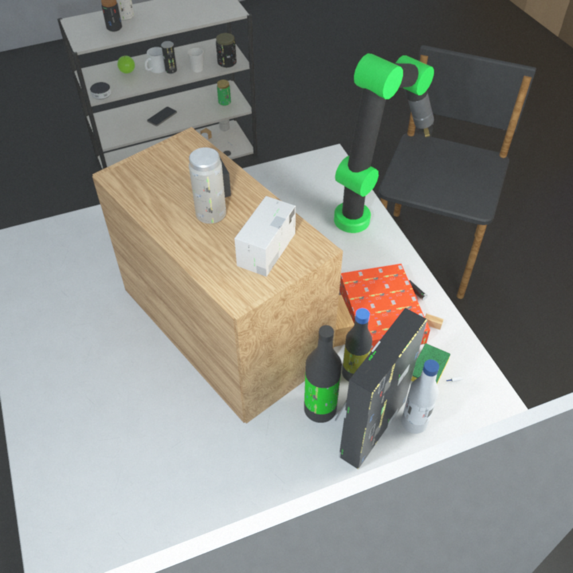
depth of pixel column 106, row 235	189 centimeters
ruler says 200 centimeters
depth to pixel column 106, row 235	200 centimeters
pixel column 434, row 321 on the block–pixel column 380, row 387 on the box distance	52 centimeters
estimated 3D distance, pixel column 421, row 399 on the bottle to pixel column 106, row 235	107 centimeters
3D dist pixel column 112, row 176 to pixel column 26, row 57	316 centimeters
